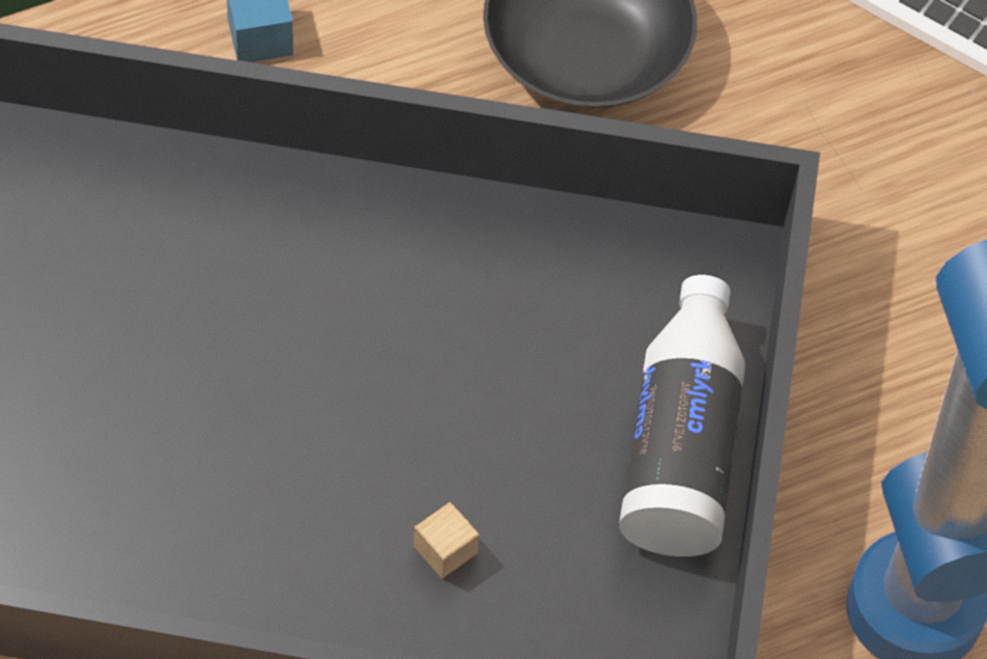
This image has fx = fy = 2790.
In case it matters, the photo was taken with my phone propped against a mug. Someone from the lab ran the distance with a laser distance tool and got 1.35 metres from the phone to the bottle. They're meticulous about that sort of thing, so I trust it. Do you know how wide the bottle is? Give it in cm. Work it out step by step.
Depth ≈ 135.0 cm, as given
Edge pixels: (637, 408), (737, 423)
Size in the image = sqrt((737 - 637)^2 + (423 - 408)^2) = 101 px
Real size = depth * size in the image / focal length = 135.0 * 101 / 2790 = 4.9 cm
